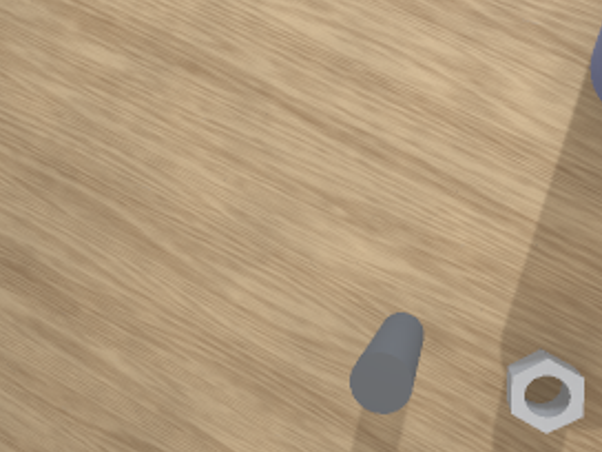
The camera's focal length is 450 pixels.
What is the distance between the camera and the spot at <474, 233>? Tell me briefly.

It's about 10.1 inches away.

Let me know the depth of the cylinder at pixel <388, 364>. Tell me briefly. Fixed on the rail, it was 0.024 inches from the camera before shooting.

Roughly 7.3 inches. The 0.024 inches figure must have the wrong number or unit.

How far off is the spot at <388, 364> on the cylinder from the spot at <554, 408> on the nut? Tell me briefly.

approx 5 inches

